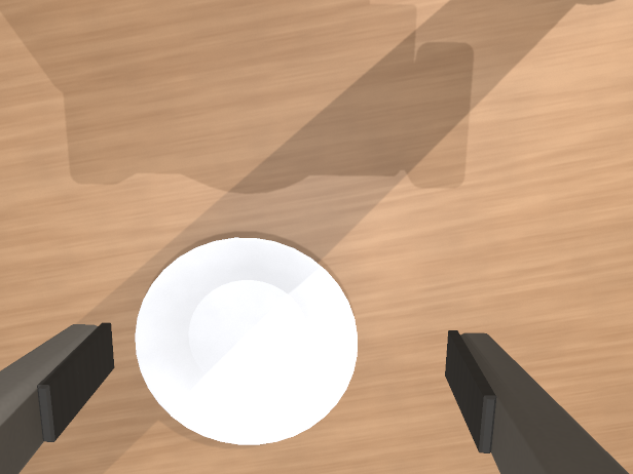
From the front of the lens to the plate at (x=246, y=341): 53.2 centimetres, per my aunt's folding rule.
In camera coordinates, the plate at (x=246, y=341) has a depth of 53.2 centimetres.
